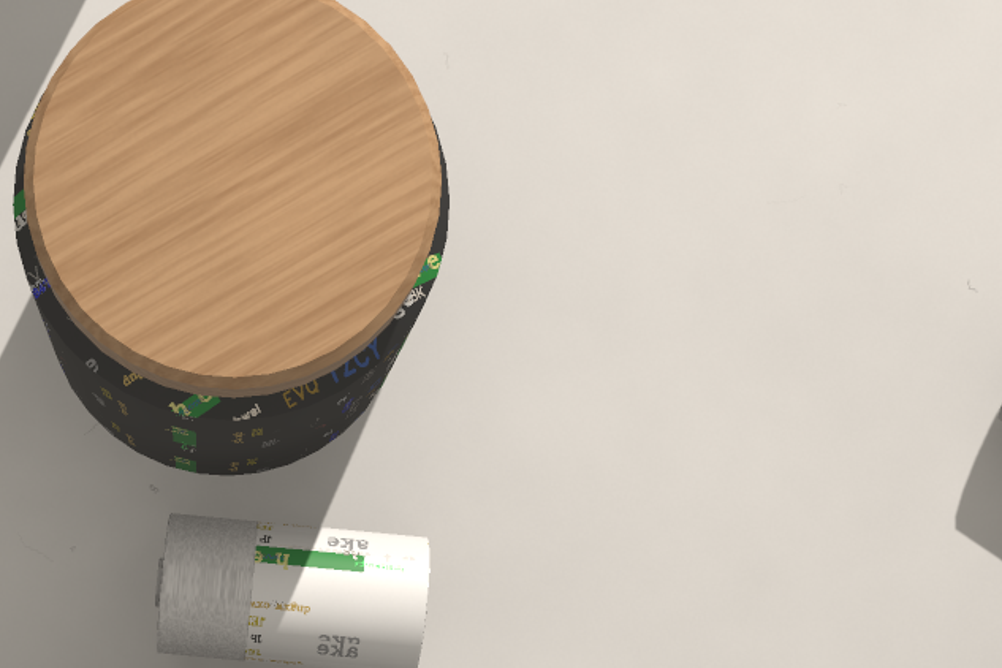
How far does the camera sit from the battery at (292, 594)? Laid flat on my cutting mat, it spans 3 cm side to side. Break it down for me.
True size ≈ 3.0 cm (as stated)
Endpoints: (285, 663), (298, 526)
Size in the image = √((298 - 285)² + (663 - 526)²) = 138 px
Focal length ≈ 2310 px
Distance = focal length · true size / size in the image = 2310 · 3.0 / 138 = 50.2 cm
